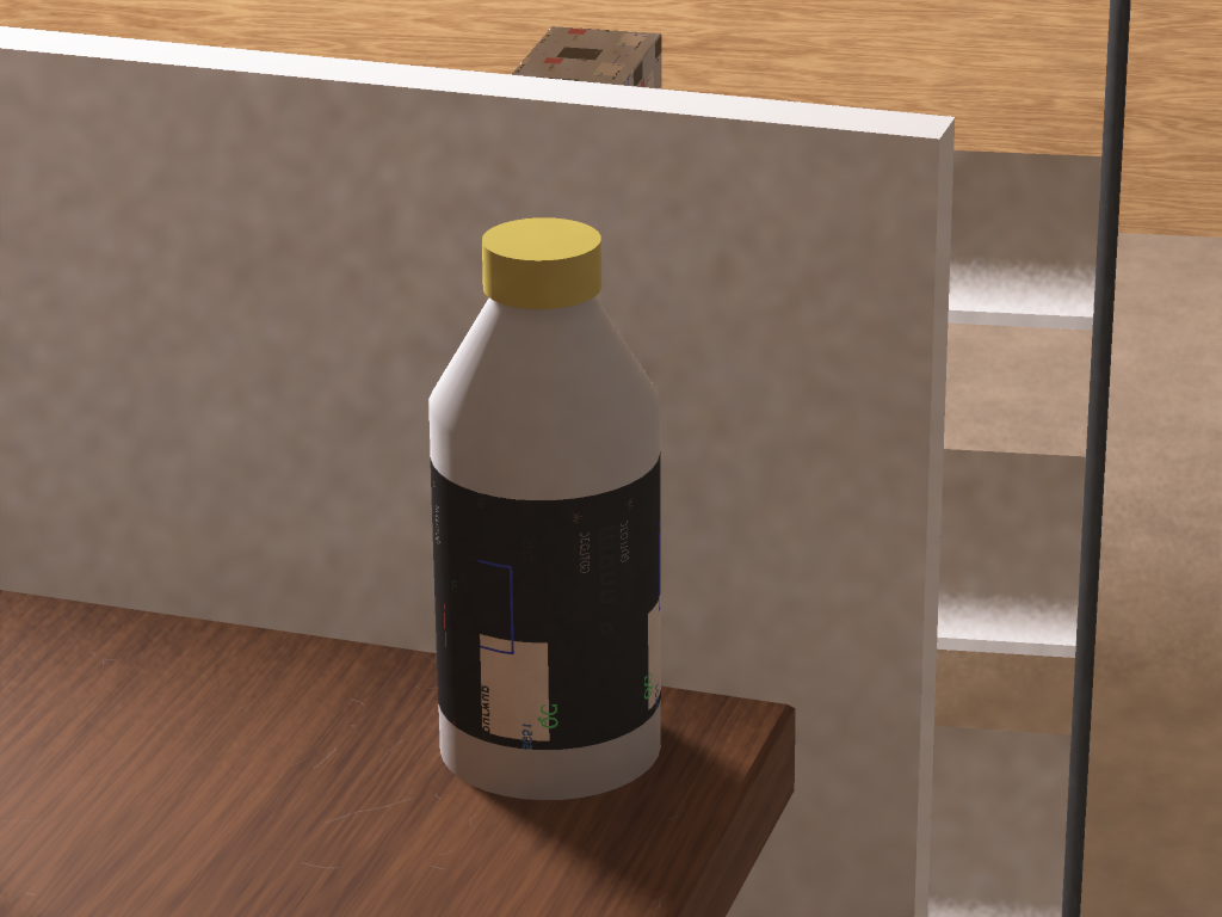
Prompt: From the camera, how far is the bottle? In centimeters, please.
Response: Approx. 88.1 centimeters.

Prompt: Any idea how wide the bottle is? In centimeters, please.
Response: Approx. 5.8 centimeters.

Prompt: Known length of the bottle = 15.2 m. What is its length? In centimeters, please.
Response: That 15.2 m doesn't fit this picture. I'd estimate 15.2 centimeters.

